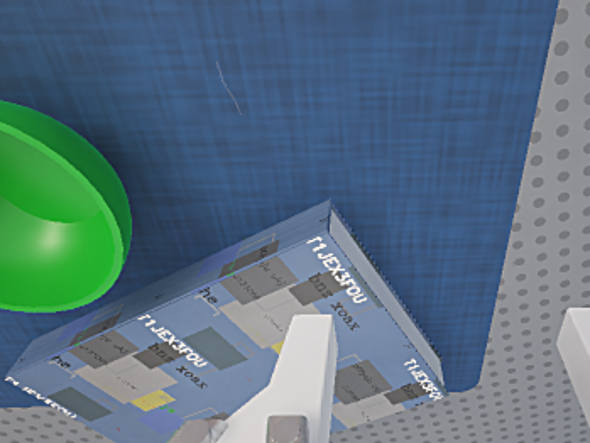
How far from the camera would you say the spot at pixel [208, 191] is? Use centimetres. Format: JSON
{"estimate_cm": 21.1}
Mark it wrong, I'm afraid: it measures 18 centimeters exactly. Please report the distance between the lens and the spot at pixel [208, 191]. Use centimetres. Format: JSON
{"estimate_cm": 18}
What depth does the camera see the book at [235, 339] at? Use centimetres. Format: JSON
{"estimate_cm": 19.7}
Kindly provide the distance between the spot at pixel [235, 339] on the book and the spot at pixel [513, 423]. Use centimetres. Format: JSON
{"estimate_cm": 18.6}
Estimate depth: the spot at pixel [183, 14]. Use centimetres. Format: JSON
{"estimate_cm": 14.3}
